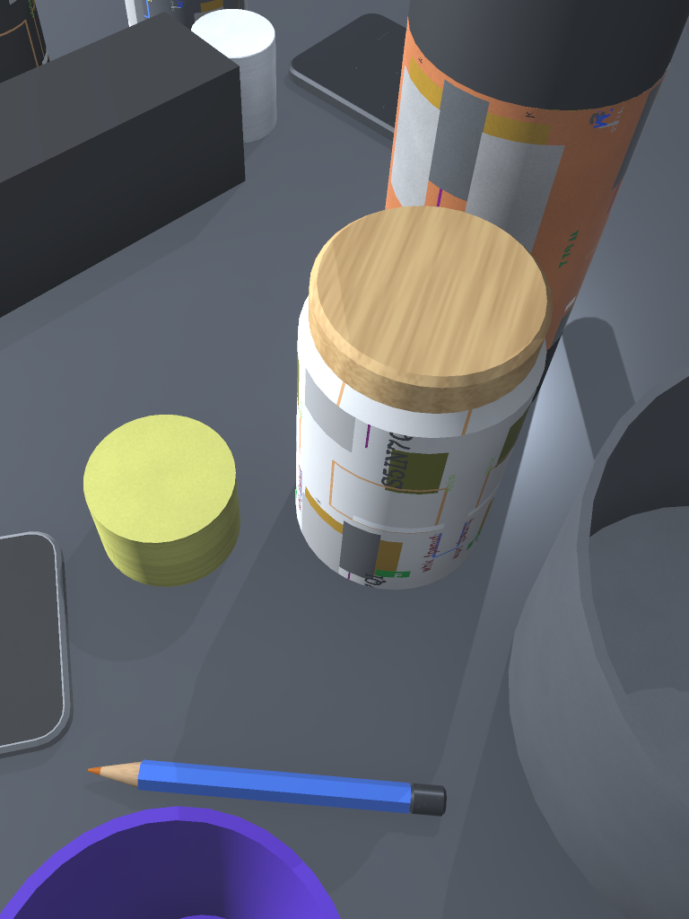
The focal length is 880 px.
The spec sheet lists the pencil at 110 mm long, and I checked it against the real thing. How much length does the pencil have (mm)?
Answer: 110mm.
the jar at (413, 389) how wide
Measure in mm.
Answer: 65mm
